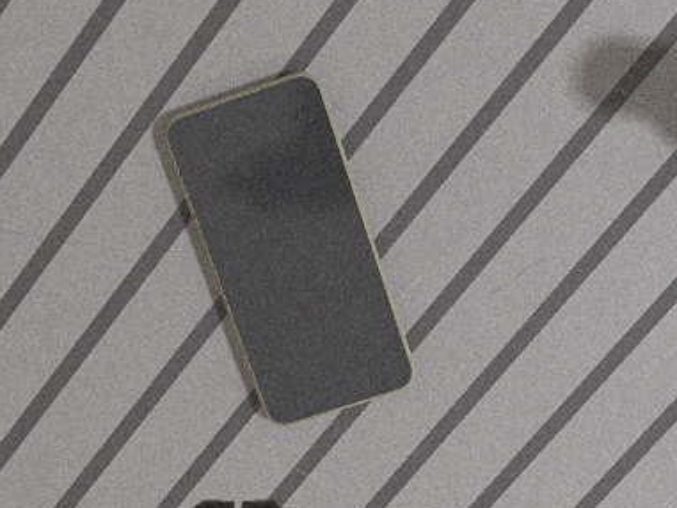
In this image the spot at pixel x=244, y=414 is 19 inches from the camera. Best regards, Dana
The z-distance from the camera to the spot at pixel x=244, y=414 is 19 inches.
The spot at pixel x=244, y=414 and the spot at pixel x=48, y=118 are 8.5 inches apart.
